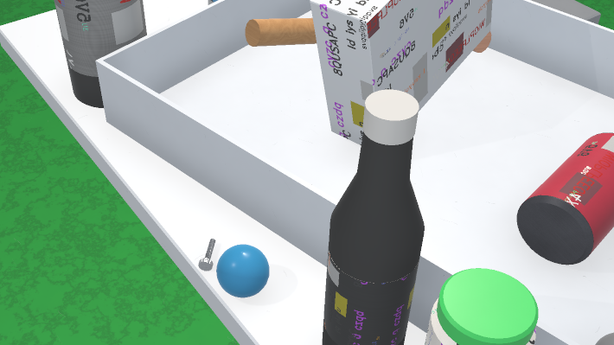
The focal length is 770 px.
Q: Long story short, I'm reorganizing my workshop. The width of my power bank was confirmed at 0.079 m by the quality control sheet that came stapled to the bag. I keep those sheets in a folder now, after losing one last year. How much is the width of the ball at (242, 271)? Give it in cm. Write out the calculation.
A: Depth ≈ 60.5 cm
Endpoints: (216, 270), (269, 270)
Size in pixels = 269 − 216 = 53 px
Physical size = depth × size in pixels ÷ focal length = 60.5 × 53 ÷ 770 = 4.2 cm
